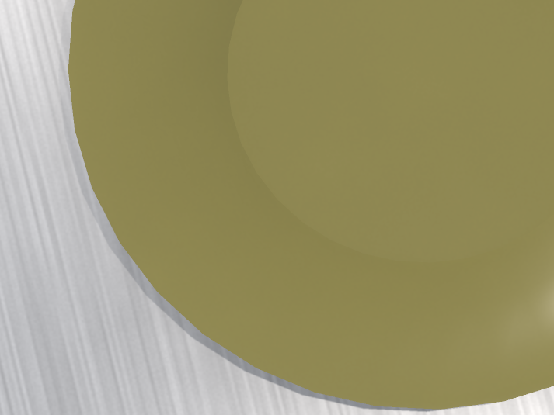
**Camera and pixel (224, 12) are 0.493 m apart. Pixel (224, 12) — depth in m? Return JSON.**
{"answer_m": 0.493}

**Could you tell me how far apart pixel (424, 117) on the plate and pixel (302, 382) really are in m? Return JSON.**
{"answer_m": 0.055}

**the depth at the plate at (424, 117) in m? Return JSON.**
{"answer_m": 0.489}

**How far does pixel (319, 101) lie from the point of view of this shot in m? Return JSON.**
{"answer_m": 0.49}

